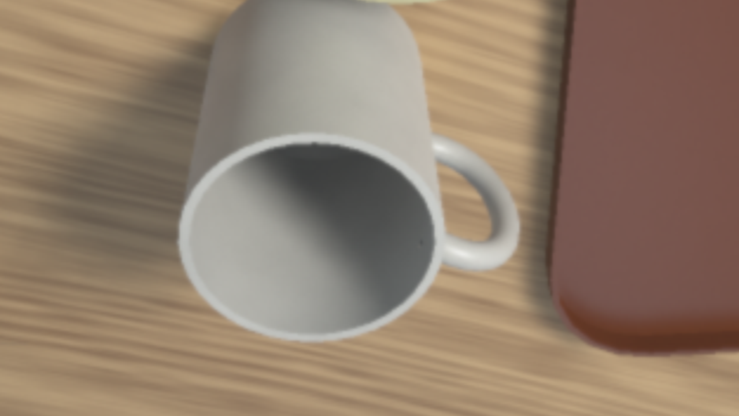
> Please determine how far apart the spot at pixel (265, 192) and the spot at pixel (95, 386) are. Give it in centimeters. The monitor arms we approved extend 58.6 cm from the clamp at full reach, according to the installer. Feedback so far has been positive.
15.9
